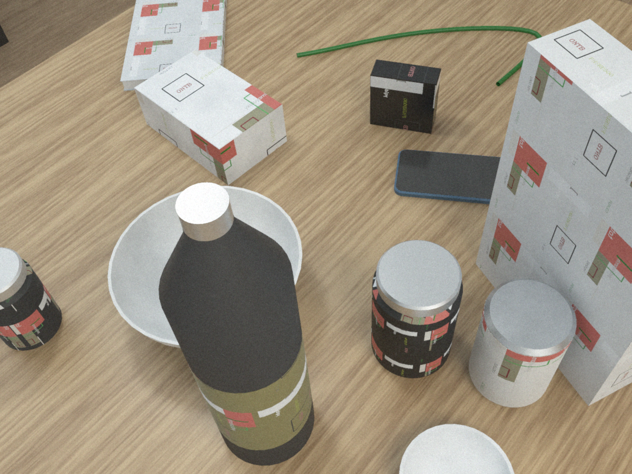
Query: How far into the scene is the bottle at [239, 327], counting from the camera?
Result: I'd estimate 40.1 centimeters.
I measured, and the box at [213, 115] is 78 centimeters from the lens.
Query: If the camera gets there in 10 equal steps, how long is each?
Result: It works out to 7.8 centimeters.
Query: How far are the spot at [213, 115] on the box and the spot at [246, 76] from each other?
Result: 16.1 centimeters
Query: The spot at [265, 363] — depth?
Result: 44.2 centimeters.
